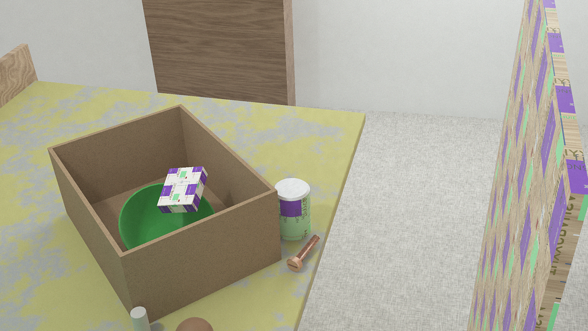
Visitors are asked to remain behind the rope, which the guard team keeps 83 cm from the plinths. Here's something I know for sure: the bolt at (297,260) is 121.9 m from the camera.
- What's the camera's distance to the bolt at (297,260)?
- That 121.9 m doesn't fit this picture. I'd estimate 121.9 cm.
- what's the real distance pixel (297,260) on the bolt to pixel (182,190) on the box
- 25.7 cm
